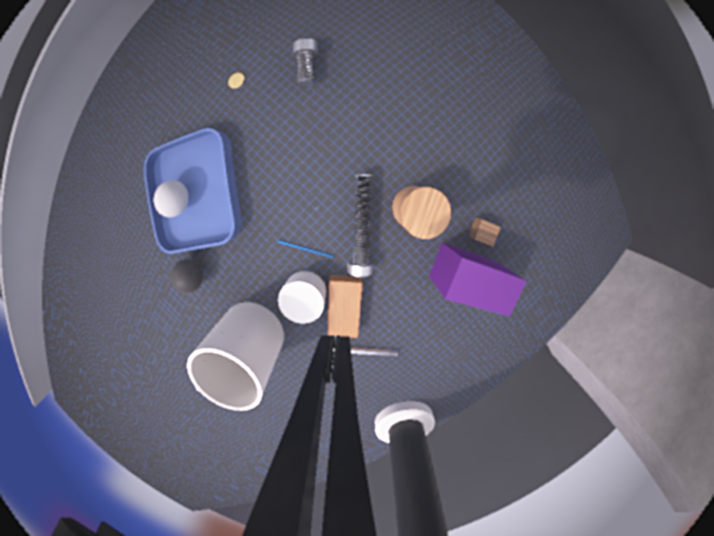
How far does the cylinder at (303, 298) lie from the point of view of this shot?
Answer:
Around 0.254 meters.
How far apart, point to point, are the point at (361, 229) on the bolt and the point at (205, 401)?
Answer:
0.381 meters
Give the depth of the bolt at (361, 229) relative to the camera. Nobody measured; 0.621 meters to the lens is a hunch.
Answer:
0.247 meters from the camera.
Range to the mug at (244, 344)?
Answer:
0.223 meters or so.
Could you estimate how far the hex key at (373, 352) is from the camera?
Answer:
Its depth is about 0.305 meters.
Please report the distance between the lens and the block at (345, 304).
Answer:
Its depth is about 0.271 meters.
